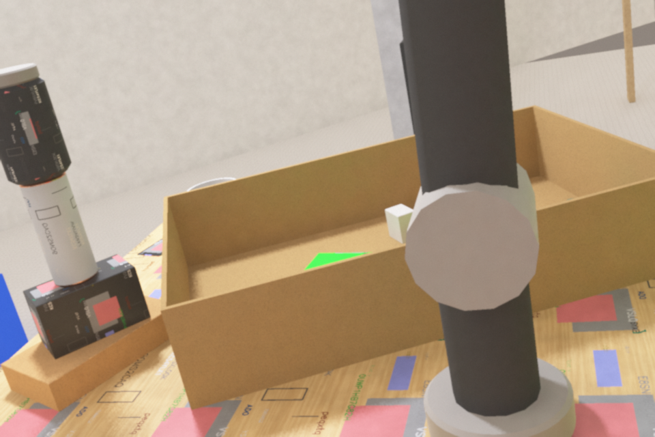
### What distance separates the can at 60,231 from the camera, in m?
Approx. 0.86 metres.

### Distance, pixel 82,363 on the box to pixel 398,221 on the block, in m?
Approx. 0.46 metres.

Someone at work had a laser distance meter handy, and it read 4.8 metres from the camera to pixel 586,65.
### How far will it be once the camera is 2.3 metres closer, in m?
2.5 metres.

